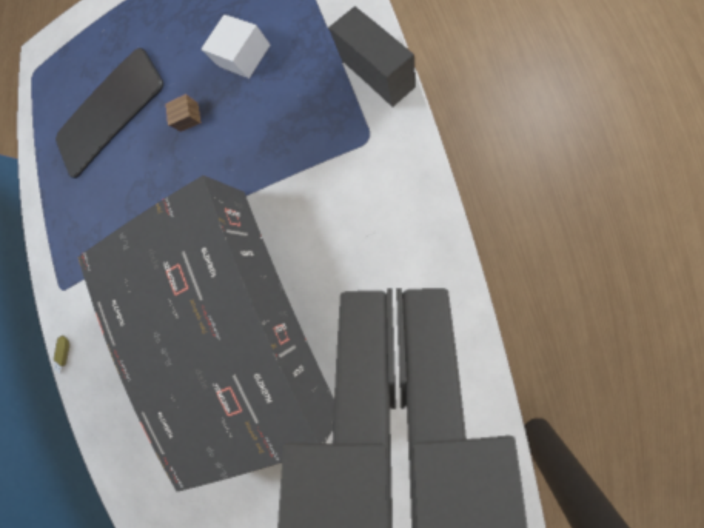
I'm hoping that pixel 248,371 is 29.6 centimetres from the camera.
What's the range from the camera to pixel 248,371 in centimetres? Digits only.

30.5

